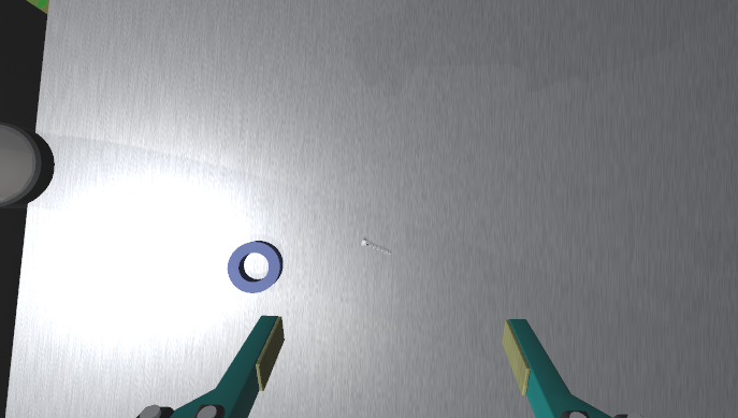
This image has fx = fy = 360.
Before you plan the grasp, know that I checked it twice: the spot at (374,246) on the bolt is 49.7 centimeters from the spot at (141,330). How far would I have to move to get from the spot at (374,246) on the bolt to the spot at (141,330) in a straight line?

49.7 centimeters

